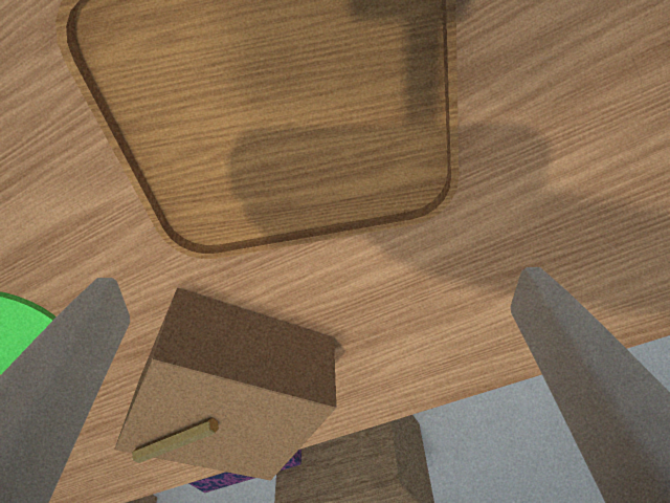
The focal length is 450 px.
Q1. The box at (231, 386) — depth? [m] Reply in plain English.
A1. The distance from the camera to the box at (231, 386) is 0.258 m.

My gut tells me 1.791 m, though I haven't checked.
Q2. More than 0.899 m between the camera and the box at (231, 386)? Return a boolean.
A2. False

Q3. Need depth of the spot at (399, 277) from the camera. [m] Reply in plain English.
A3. Relative to the camera, the spot at (399, 277) sits at a depth of 0.286 m.

